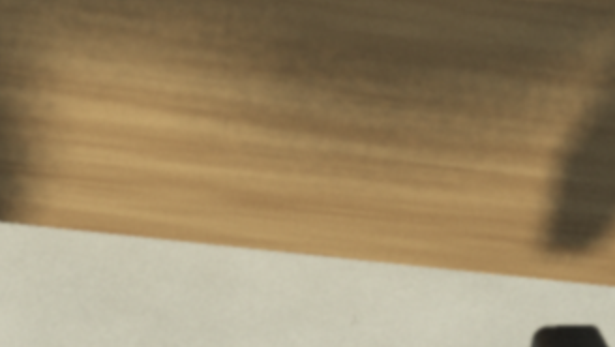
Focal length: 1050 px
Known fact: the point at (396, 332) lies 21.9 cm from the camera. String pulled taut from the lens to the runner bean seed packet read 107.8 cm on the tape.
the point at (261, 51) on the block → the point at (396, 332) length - 10 cm
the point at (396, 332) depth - 21.9 cm
